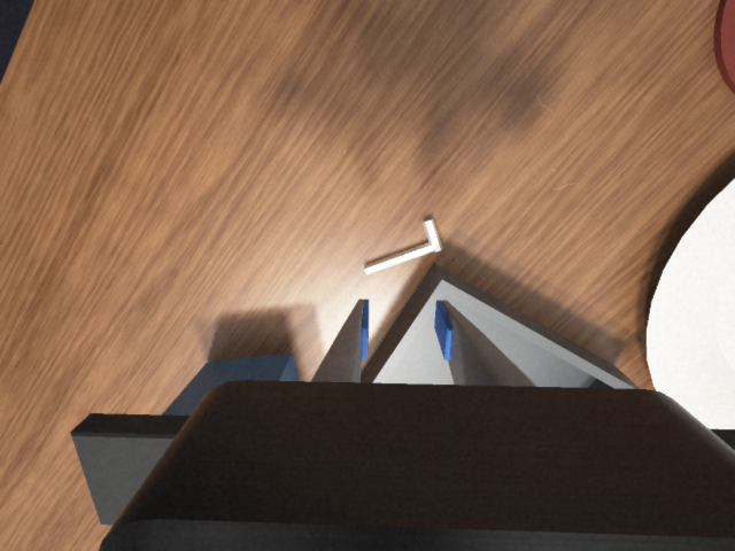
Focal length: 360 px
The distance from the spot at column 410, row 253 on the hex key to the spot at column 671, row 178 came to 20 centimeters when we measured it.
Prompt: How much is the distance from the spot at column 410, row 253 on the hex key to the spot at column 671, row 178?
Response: 20 centimeters

